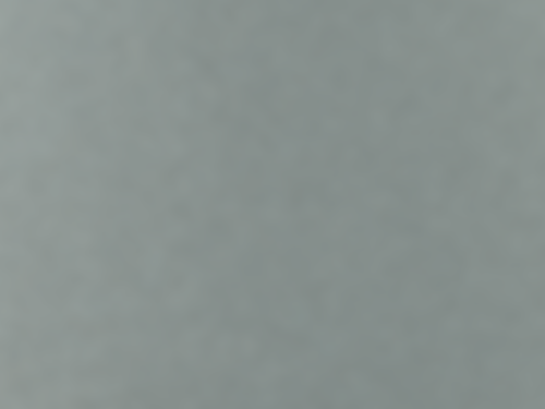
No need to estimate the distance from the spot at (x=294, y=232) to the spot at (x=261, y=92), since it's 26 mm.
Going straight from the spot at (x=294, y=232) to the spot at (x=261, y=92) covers 26 mm.
